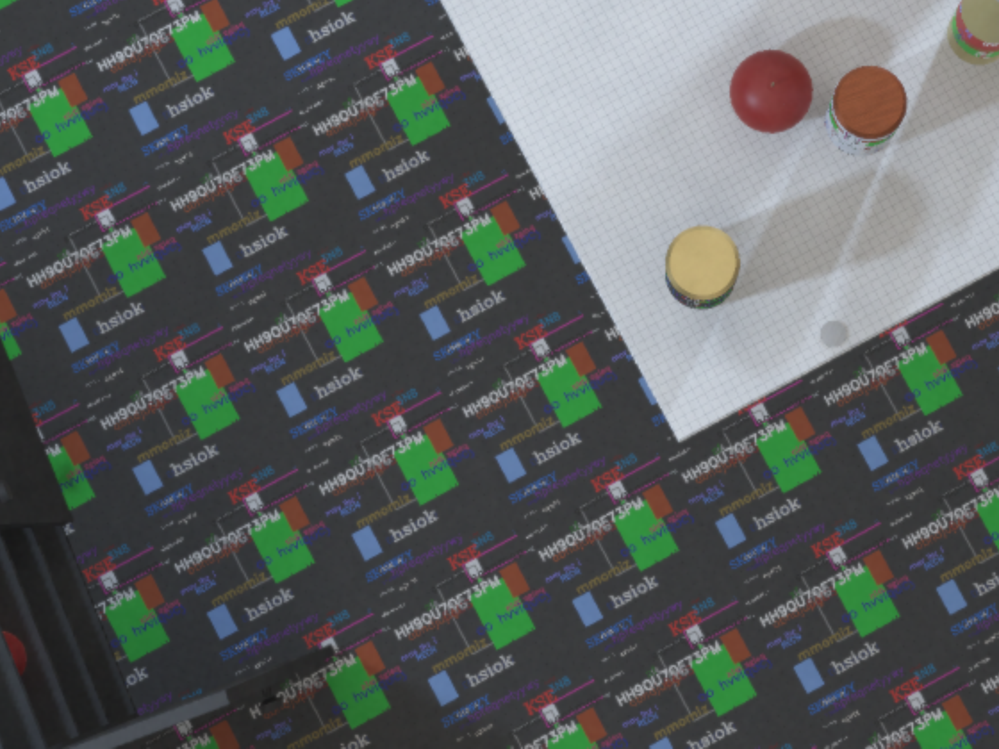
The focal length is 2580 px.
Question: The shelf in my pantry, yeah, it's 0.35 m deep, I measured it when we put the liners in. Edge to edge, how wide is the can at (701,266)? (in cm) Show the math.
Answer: Depth ≈ 226.7 cm
Edge pixels: (666, 267), (739, 267)
Span in the image = 739 - 666 = 73 px
Actual span = depth * span in the image / focal length = 226.7 * 73 / 2580 = 6.4 cm
